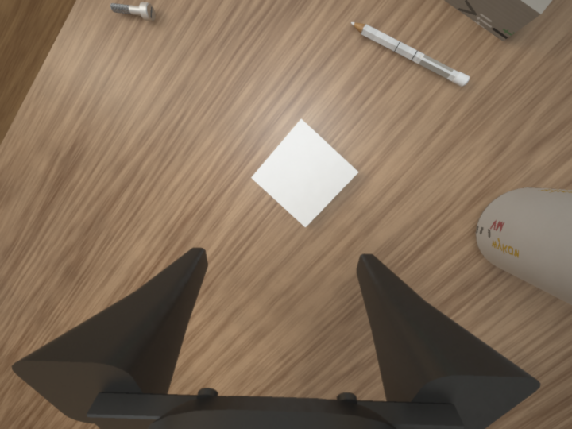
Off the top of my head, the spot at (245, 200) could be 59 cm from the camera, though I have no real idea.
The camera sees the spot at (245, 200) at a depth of 21 cm.
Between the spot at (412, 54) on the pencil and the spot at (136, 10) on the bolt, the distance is 22 cm.
